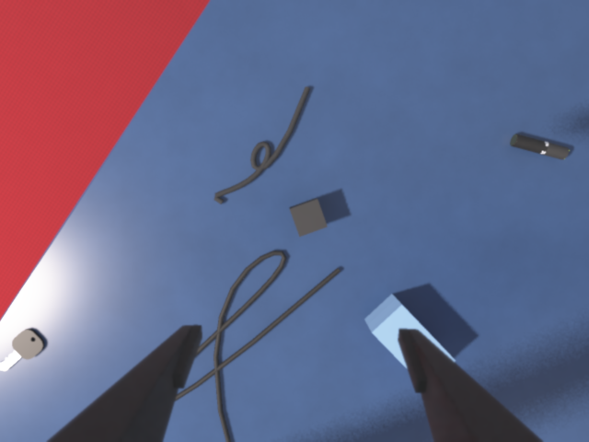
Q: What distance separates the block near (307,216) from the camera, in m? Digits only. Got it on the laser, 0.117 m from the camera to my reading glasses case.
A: 0.335
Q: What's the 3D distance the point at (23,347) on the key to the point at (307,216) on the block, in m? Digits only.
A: 0.264
